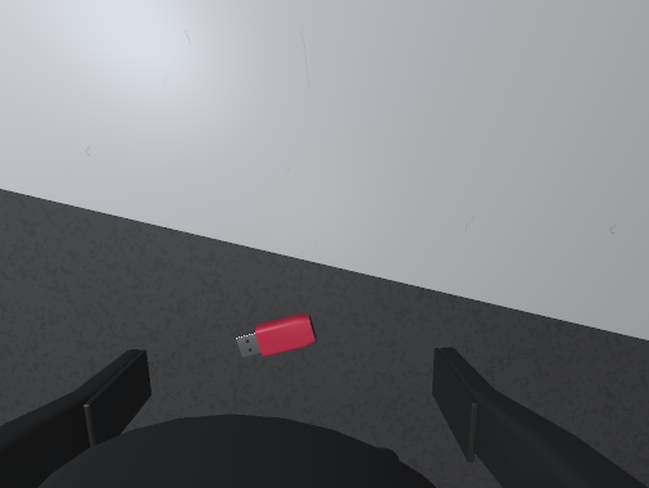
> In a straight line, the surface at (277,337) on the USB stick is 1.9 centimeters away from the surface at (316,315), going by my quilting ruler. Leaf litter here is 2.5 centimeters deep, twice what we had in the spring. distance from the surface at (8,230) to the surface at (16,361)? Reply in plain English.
I get 6.2 centimeters.
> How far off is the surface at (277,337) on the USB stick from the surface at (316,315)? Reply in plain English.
The answer is 1.9 centimeters.
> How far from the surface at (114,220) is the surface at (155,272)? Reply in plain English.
Straight line: 2.8 centimeters.
